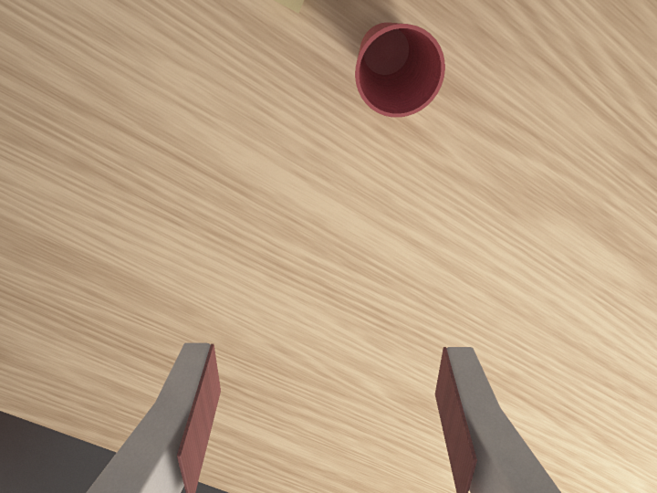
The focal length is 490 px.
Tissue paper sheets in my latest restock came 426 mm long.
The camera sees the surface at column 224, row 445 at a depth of 745 mm.
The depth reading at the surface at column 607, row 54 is 463 mm.
